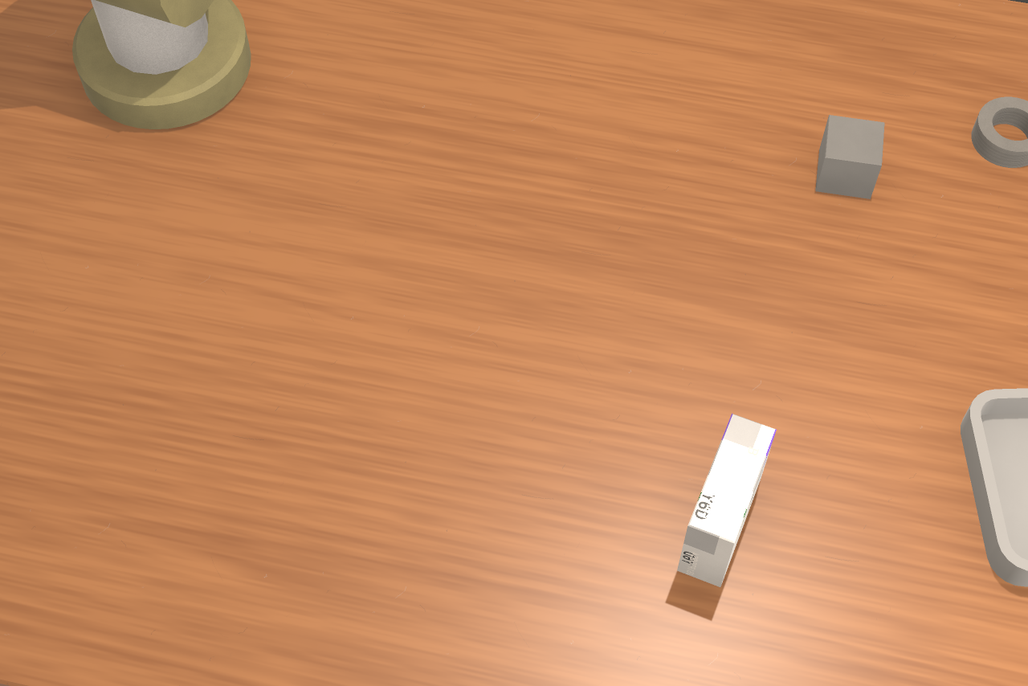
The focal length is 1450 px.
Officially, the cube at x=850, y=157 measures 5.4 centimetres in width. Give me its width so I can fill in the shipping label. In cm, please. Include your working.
Actual span ≈ 5.4 cm, as given
Answer: 5.4 cm
